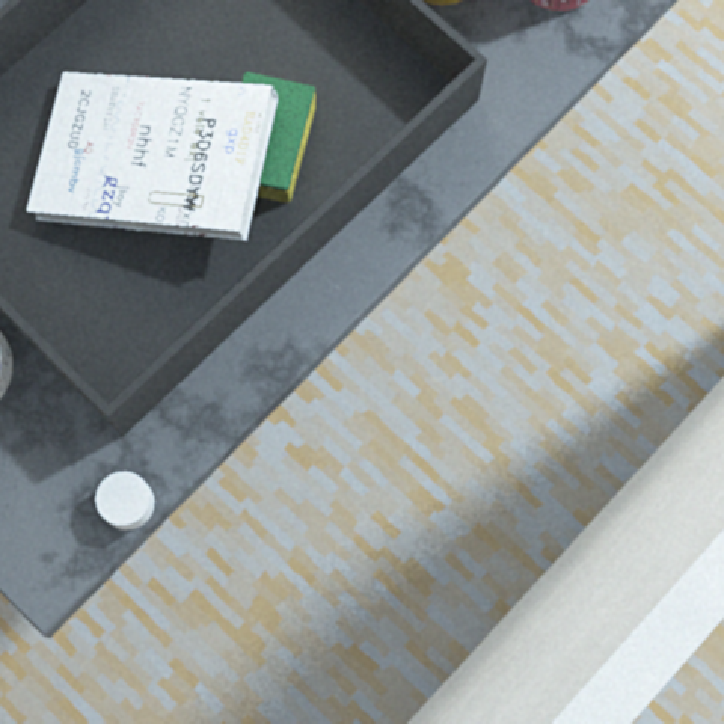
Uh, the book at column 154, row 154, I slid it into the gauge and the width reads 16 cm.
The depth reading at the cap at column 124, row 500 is 136.9 cm.
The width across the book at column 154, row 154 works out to 16 cm.
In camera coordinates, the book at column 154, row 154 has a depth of 143.2 cm.
